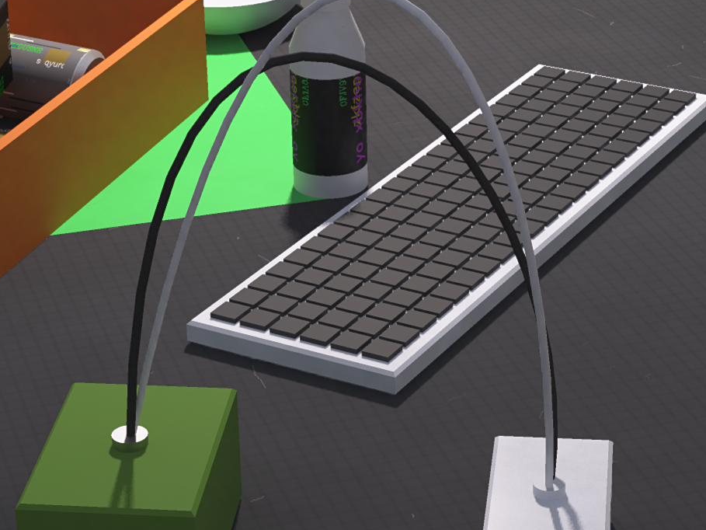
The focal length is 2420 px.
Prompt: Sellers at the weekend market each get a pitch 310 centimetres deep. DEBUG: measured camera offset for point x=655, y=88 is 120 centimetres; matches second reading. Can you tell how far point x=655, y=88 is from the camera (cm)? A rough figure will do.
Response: 120 centimetres.

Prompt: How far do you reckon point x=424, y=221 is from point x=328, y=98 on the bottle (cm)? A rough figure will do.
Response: Around 8 centimetres.

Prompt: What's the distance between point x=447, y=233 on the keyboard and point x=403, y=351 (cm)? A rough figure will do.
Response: Around 11 centimetres.

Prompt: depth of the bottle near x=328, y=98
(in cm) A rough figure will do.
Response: Around 110 centimetres.

